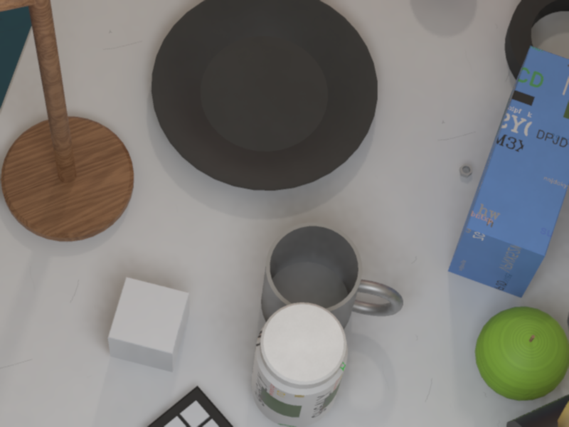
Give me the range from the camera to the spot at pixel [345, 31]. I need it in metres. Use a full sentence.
The spot at pixel [345, 31] sits 1.44 m from the camera.
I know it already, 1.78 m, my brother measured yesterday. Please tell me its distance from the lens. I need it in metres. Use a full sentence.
The spot at pixel [345, 31] sits 1.78 m from the camera.
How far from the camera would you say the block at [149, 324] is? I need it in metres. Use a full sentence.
Along the camera's viewing axis, the block at [149, 324] is 1.61 m out.
